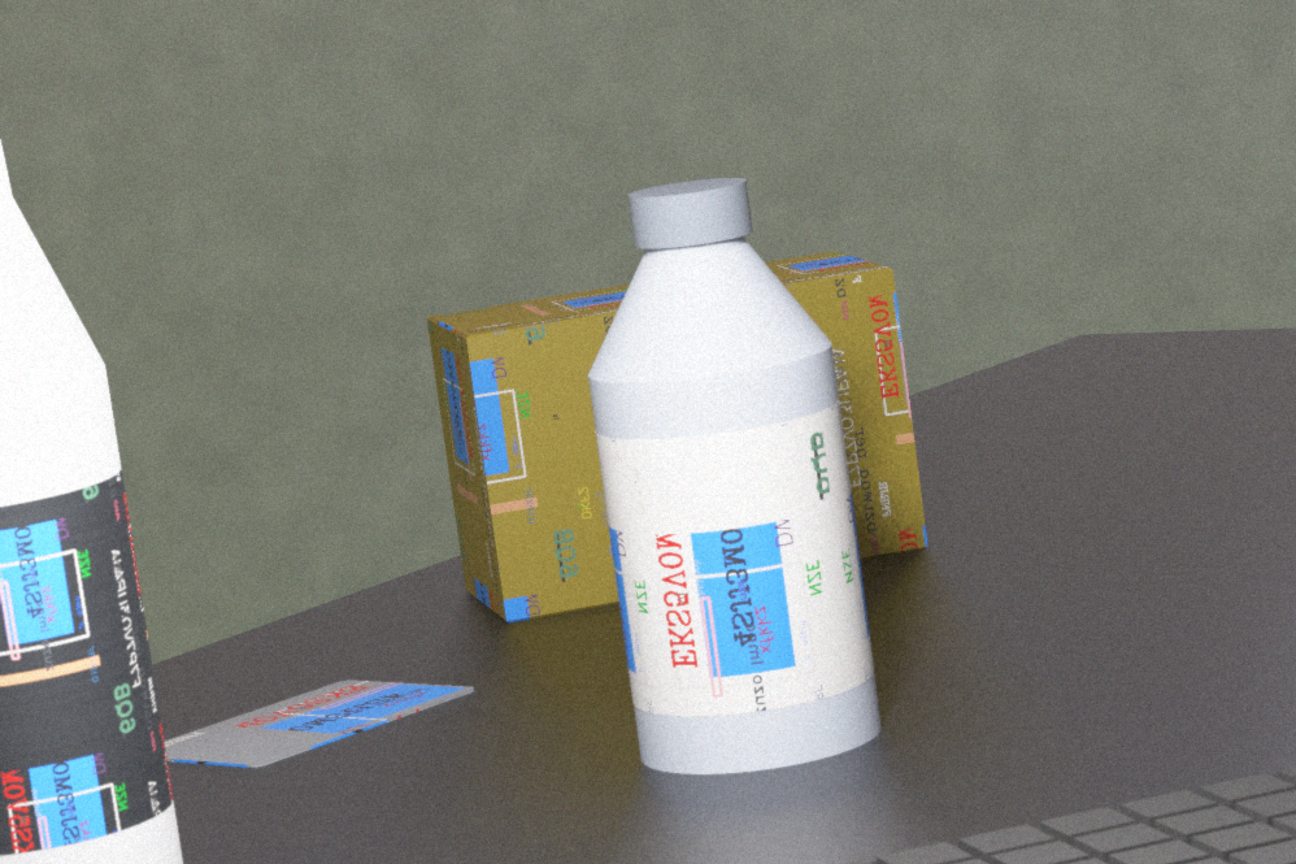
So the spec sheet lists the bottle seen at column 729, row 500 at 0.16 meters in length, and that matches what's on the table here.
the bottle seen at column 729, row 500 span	0.16 meters
